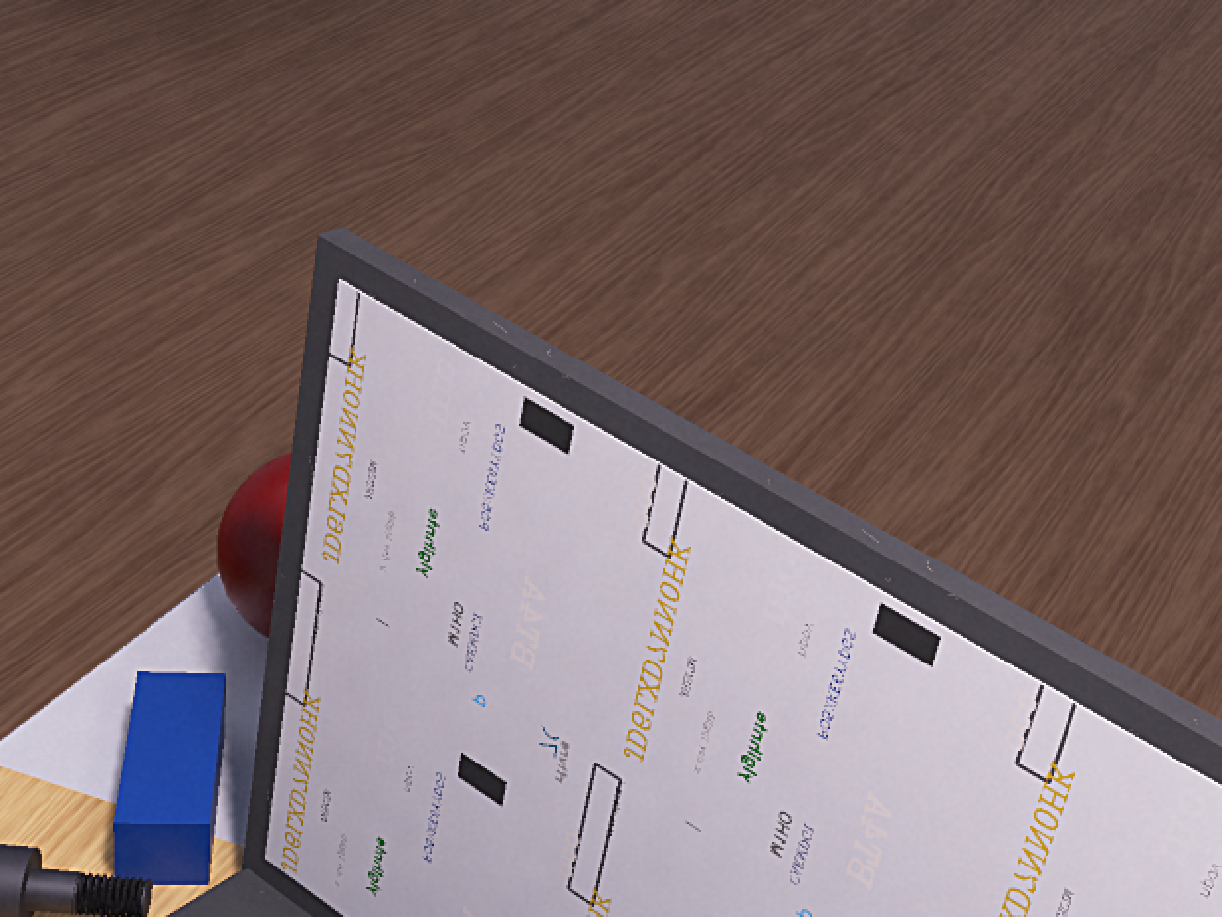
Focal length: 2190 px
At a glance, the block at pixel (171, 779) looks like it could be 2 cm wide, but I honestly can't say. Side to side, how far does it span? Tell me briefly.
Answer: Approximately 2.7 cm.
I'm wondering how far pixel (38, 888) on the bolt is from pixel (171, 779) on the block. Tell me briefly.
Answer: Looks like 4.8 cm.
